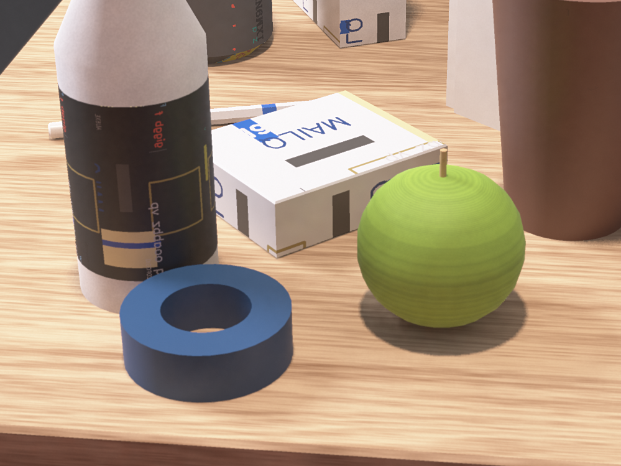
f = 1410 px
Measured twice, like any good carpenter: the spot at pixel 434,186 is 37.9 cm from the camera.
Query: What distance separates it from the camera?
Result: 37.9 cm
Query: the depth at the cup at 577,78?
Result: about 40.6 cm
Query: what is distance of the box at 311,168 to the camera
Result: about 44.1 cm
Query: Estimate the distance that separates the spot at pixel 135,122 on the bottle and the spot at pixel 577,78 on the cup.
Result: about 12.8 cm
